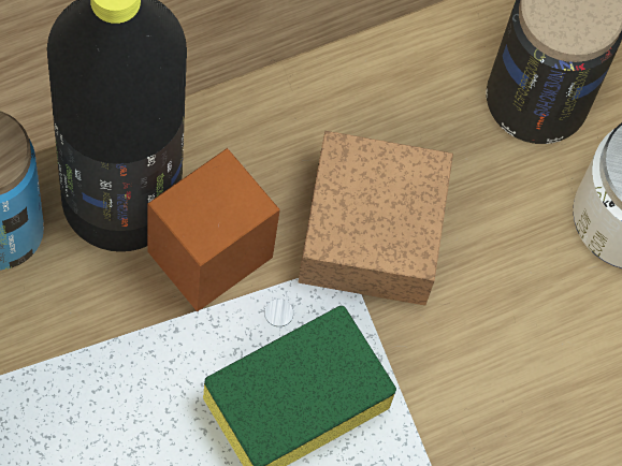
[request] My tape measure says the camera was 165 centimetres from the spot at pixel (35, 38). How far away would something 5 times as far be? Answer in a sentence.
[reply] Going by the figure you gave, it's 825 centimetres.
